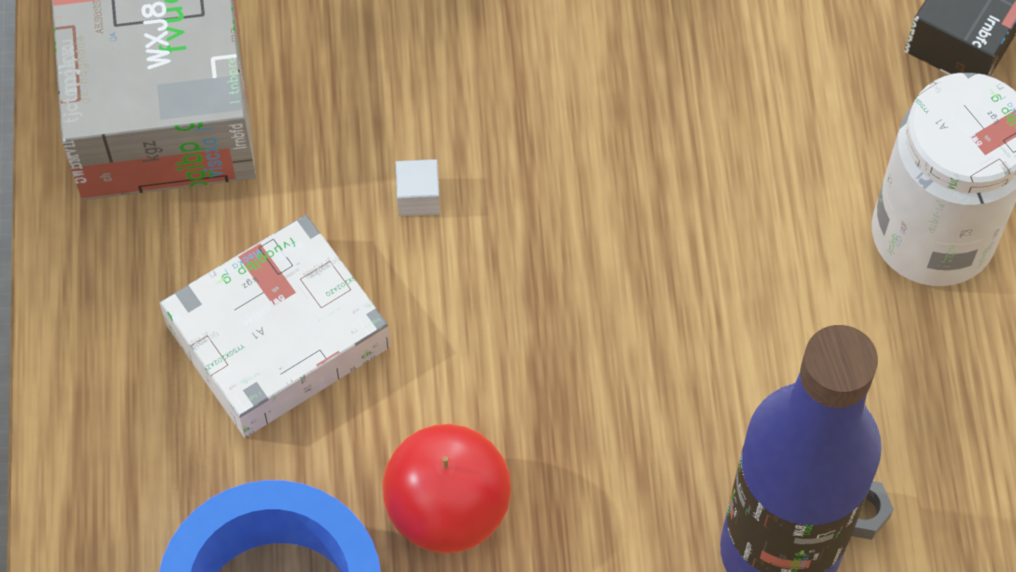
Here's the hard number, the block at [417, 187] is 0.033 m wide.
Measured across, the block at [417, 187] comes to 0.033 m.
